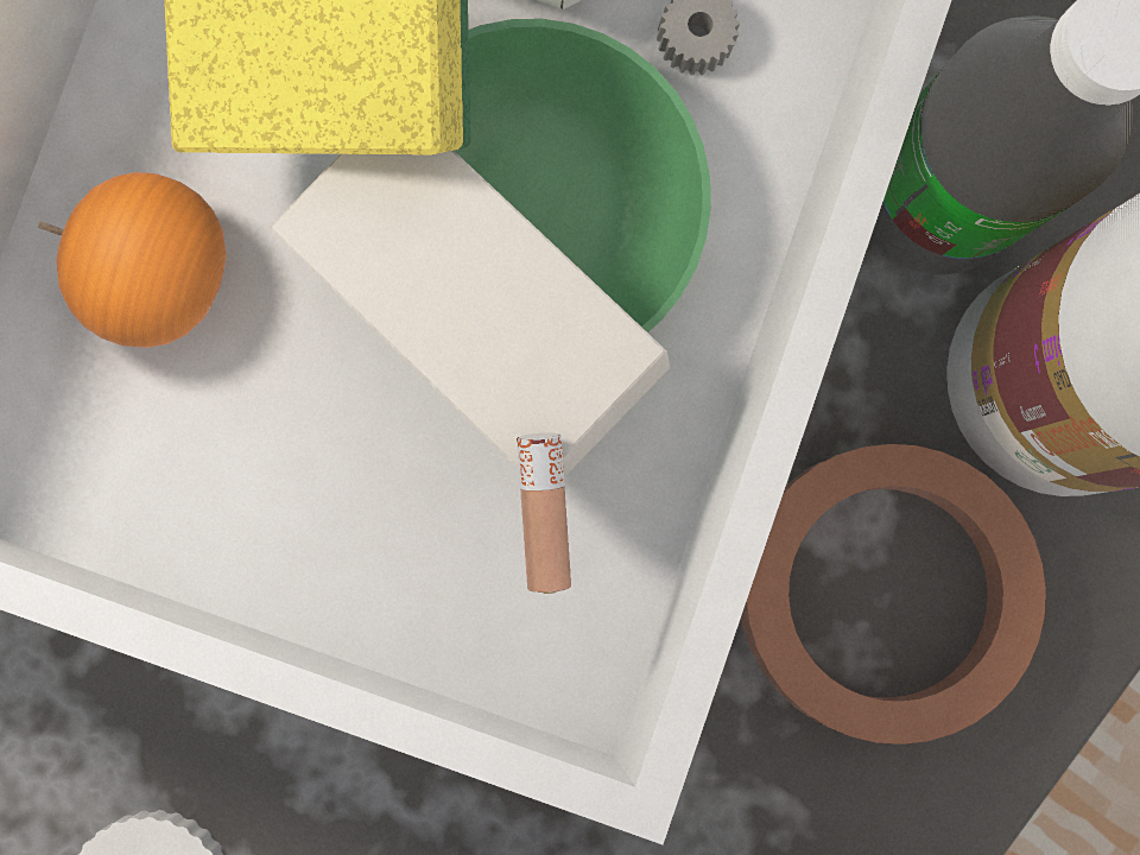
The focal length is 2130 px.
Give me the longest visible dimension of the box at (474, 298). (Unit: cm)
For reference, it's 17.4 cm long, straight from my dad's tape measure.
17.4
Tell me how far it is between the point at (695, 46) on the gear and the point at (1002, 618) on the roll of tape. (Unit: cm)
31.4
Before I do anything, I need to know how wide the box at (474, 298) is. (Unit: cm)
8.3
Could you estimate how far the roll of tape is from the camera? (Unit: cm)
101.8
